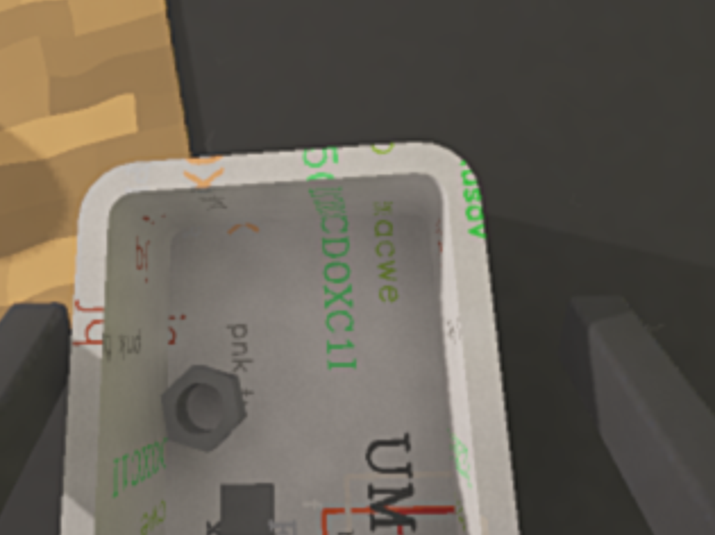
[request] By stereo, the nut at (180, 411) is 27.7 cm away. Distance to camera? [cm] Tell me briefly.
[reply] Based on your figure, 27.7 cm.
